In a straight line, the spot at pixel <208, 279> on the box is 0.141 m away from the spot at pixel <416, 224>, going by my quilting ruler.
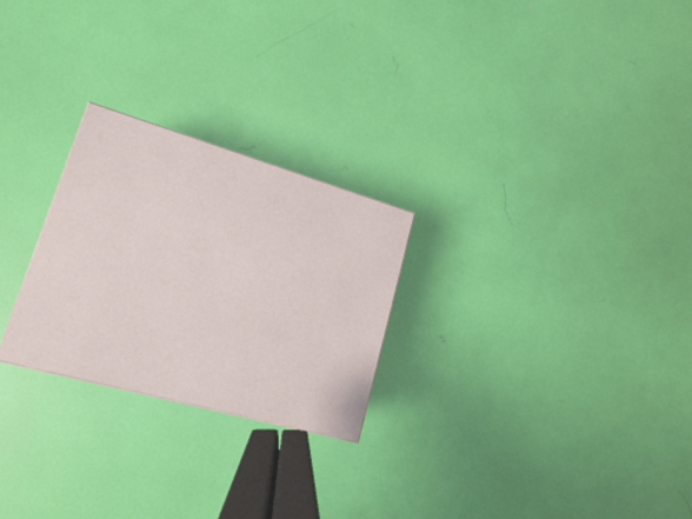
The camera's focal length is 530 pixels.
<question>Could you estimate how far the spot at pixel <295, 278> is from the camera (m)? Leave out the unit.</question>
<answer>0.229</answer>
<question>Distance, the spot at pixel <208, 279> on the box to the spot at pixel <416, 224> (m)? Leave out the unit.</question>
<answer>0.141</answer>
